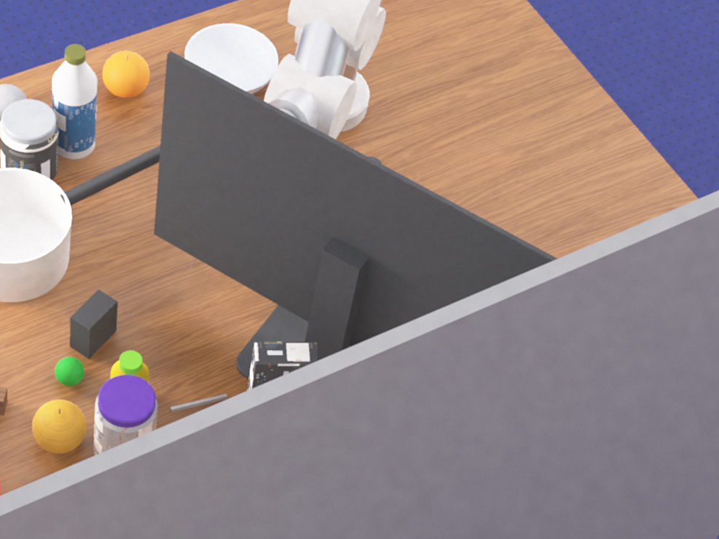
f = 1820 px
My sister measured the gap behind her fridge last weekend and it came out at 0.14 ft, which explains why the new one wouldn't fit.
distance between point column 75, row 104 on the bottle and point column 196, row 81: 1.3 ft
